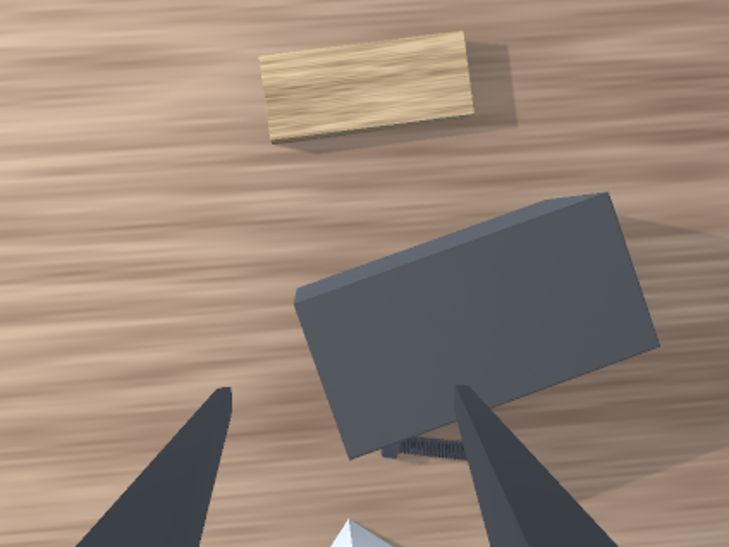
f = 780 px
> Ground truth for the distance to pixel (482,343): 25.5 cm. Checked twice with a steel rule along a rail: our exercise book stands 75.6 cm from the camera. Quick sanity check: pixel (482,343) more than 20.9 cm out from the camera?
Yes.
